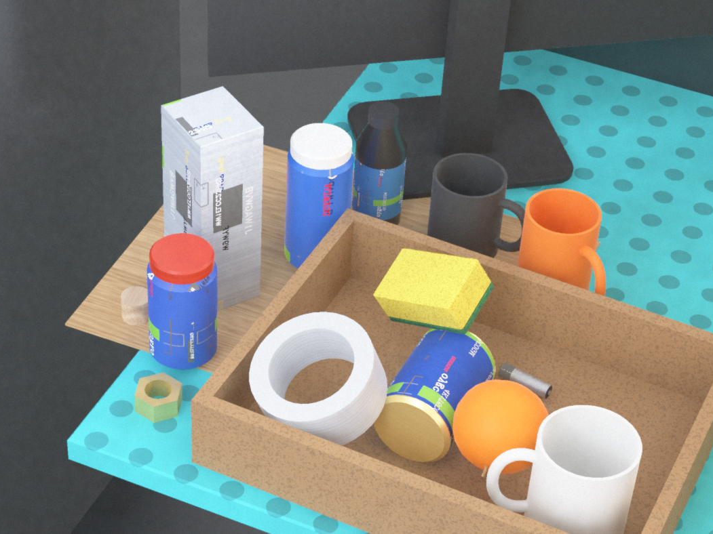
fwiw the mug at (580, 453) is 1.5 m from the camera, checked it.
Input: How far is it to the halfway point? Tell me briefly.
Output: Going by the figure you gave, it's 0.75 m.
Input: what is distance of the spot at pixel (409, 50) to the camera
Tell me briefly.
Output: The camera is 1.82 m from the spot at pixel (409, 50).
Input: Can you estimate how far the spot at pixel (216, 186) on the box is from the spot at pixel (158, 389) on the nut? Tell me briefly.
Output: I get 0.19 m.
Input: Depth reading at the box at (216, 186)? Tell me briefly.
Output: It's 1.6 m away.
